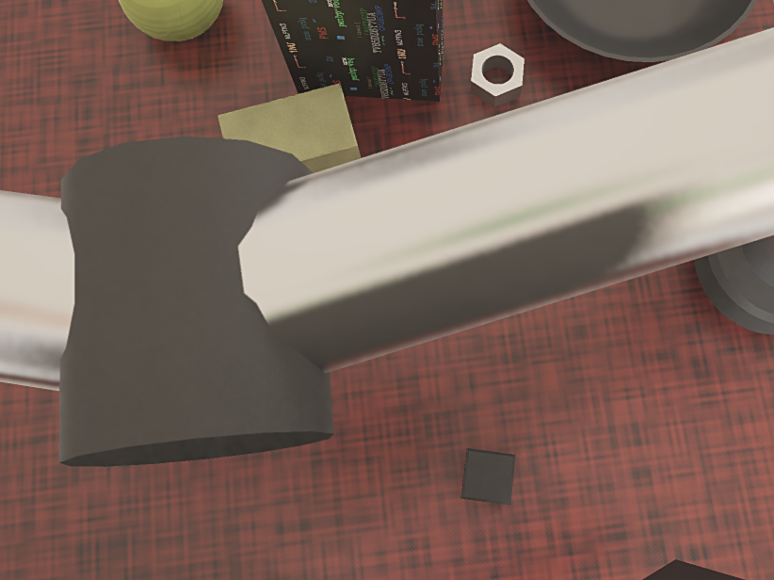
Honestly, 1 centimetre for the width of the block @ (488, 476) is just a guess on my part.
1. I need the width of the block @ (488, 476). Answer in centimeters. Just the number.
2.6
